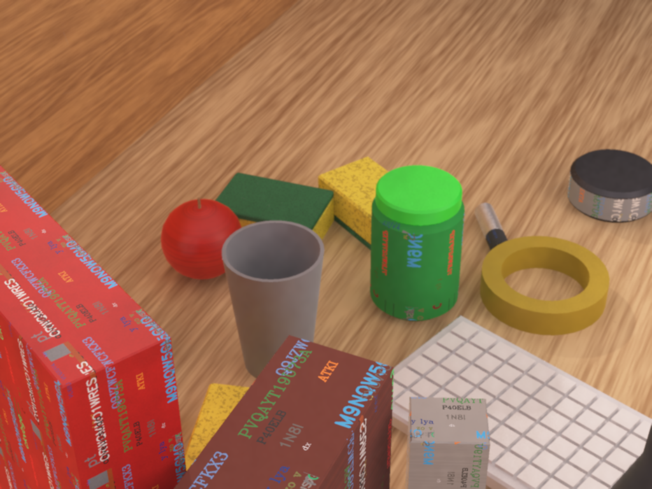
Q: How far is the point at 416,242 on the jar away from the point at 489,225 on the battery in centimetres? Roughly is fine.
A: 16
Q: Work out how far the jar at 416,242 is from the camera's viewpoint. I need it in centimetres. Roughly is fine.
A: 94
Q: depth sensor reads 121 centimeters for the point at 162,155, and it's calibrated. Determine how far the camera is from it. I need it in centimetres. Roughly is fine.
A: 121
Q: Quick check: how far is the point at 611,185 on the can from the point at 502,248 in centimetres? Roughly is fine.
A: 14
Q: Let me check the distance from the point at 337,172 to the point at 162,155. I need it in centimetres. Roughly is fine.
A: 21
